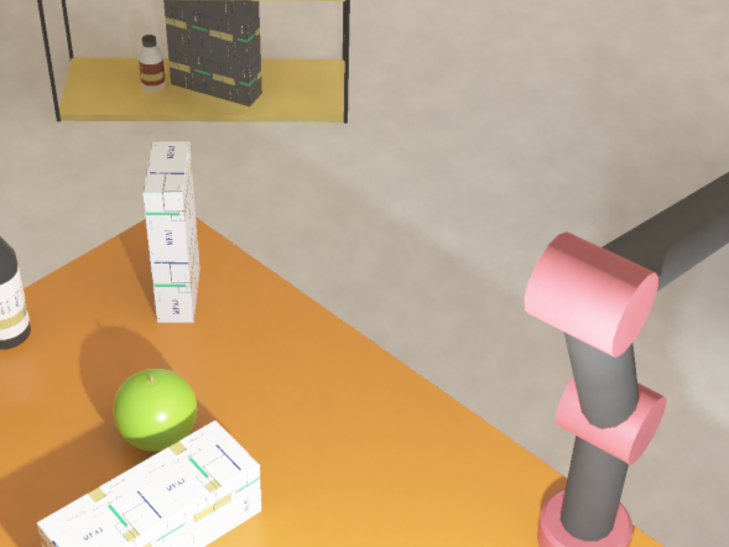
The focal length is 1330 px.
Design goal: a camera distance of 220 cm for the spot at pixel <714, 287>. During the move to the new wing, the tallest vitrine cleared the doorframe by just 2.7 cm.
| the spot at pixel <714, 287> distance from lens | 244.3 cm |
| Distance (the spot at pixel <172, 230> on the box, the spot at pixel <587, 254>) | 57.1 cm |
